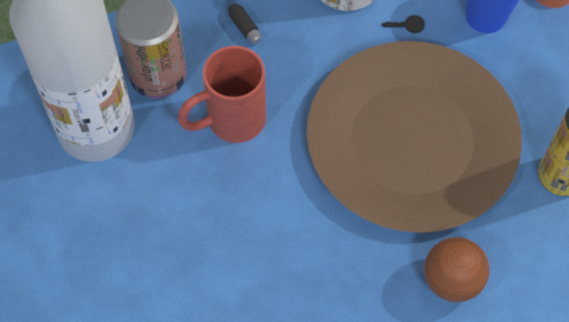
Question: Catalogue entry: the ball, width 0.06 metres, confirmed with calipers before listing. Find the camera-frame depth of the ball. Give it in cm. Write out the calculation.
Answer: Actual size = 6.0 cm (given)
Edge pixels: (424, 269), (489, 269)
Apparent size = 489 - 424 = 65 px
Focal length ≈ 1070 px
Distance from the camera = focal length × actual size / apparent size = 1070 × 6.0 / 65 = 98.8 cm
